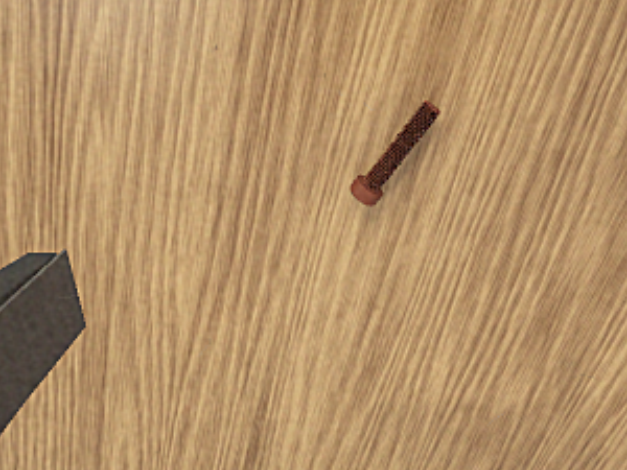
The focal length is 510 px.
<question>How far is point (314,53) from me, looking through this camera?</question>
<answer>Approx. 13.4 centimeters.</answer>
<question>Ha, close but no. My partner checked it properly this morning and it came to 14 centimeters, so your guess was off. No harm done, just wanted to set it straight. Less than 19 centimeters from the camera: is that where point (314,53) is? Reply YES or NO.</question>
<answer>YES.</answer>
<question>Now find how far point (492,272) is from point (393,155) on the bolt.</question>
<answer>Approx. 5.6 centimeters.</answer>
